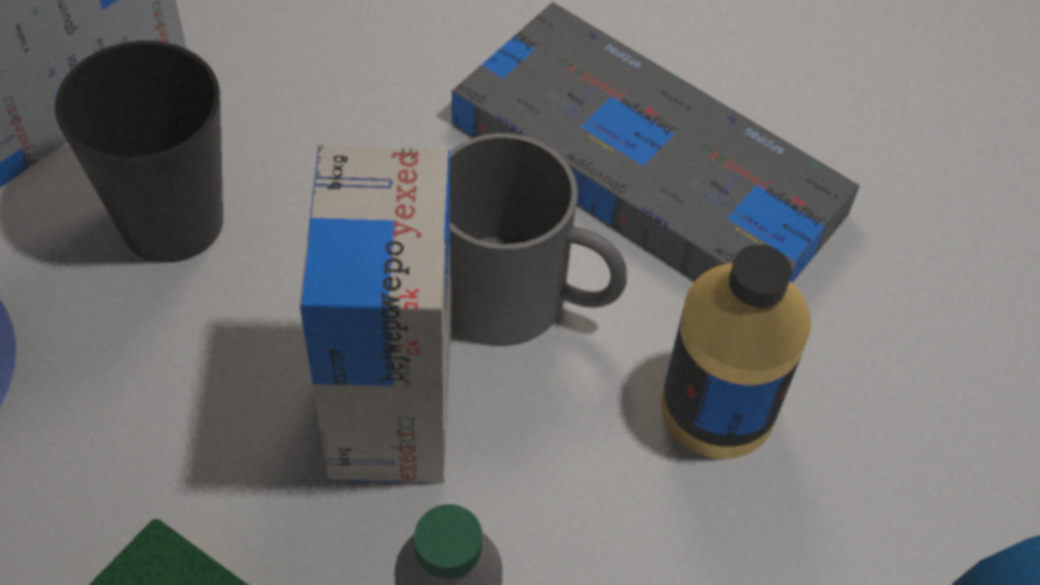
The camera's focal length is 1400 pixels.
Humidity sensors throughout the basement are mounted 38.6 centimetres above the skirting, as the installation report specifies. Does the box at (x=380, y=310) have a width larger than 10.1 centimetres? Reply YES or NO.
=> NO
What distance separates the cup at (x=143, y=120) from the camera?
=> ~82.9 centimetres
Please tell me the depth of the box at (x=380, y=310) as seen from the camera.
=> ~62.9 centimetres
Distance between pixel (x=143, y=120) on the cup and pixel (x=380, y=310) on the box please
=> ~28.4 centimetres
